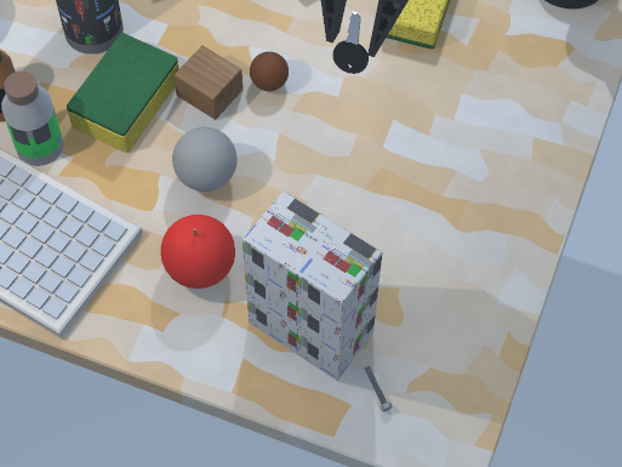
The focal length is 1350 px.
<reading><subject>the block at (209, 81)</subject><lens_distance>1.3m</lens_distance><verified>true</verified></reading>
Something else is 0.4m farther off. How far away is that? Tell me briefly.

It works out to 1.7m.

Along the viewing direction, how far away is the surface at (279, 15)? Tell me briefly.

1.385m from the camera.

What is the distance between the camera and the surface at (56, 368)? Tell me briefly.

The camera is 1.886m from the surface at (56, 368).

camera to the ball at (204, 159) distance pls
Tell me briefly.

1.235m.

